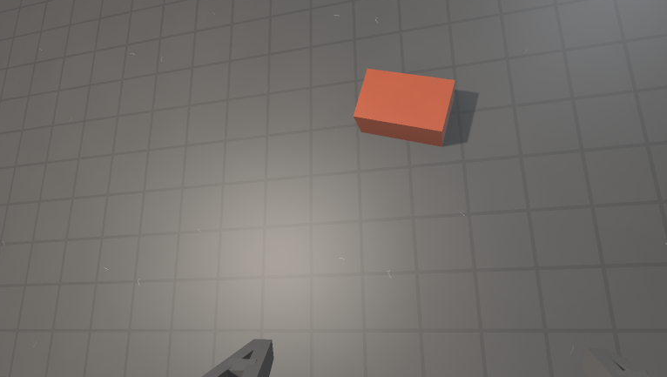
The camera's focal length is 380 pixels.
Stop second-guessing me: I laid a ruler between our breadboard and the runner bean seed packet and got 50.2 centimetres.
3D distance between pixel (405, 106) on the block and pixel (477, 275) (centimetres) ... 14
